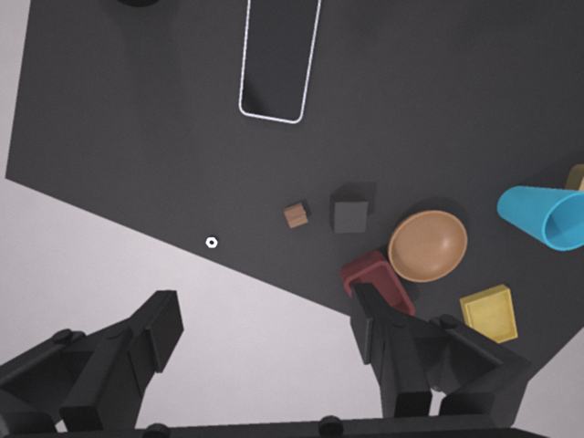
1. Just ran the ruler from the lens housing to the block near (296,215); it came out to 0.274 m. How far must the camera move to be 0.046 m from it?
0.228 m
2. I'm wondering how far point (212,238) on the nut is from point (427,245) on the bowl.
0.242 m
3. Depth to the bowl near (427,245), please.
0.298 m
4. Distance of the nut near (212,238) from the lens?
0.287 m
